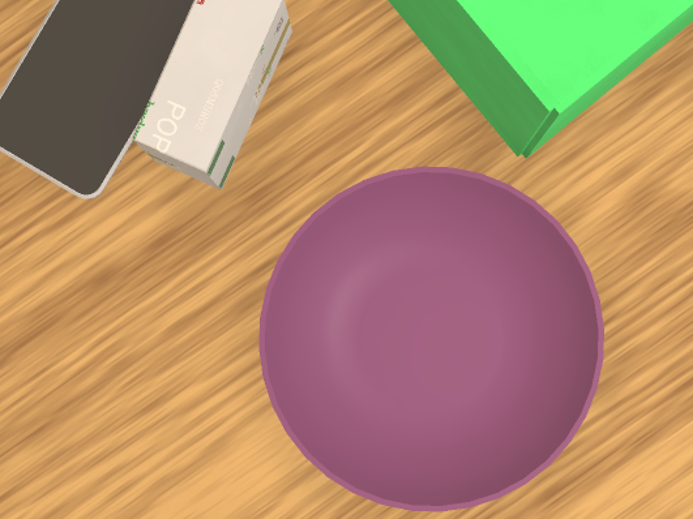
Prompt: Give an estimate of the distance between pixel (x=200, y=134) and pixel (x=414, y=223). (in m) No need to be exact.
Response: 0.2m

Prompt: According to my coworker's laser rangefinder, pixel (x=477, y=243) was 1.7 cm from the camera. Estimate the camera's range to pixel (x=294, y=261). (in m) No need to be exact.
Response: 1.7m

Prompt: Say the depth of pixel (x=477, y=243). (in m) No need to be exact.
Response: It looks closer to 1.7m, so I'd double-check that 1.7 cm.

